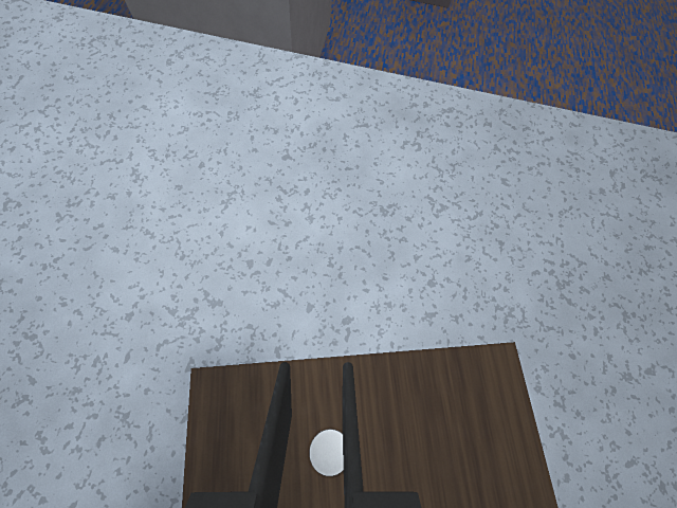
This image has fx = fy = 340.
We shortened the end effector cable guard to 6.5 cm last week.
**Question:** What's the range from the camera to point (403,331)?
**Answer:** 24.7 cm

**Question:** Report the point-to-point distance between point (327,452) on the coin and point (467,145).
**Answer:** 27.3 cm

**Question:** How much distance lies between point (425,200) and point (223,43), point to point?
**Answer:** 25.1 cm

